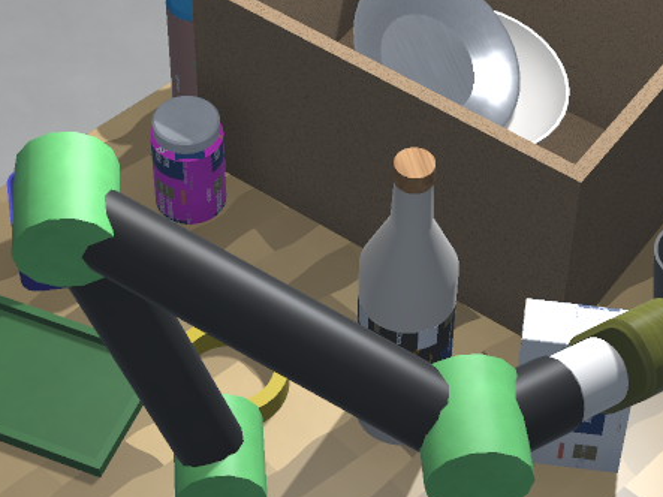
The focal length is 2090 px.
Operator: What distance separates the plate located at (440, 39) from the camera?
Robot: around 1.83 m
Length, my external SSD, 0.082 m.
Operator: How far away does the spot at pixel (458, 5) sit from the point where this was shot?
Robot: around 1.85 m
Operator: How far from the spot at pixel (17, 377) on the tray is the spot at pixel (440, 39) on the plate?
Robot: around 0.47 m
